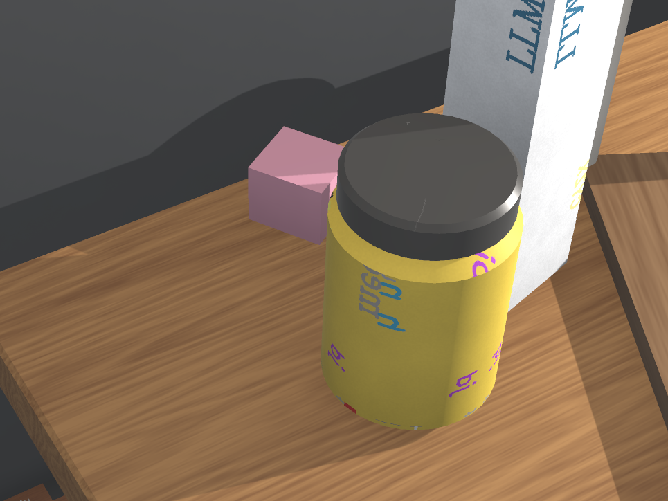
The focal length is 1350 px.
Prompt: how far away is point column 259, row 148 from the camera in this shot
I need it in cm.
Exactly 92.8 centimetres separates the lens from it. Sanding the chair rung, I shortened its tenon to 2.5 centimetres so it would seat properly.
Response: 92.8 centimetres

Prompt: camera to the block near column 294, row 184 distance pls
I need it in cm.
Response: 44.4 centimetres

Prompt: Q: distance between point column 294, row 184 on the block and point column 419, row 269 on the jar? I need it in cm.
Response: 10.2 centimetres

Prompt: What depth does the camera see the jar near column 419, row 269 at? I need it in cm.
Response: 35.2 centimetres

